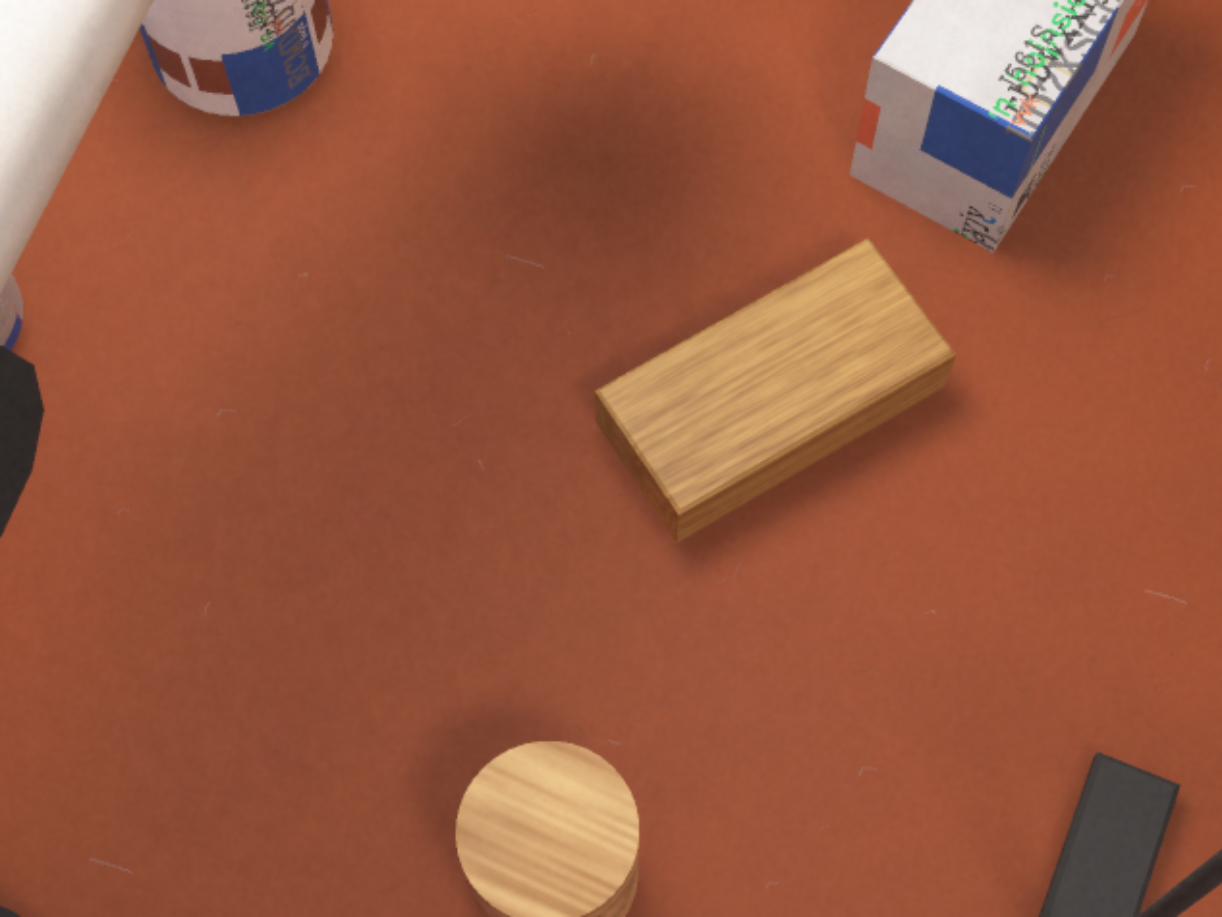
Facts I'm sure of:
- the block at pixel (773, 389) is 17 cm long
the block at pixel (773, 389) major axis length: 17 cm
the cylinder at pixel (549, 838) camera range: 88.9 cm
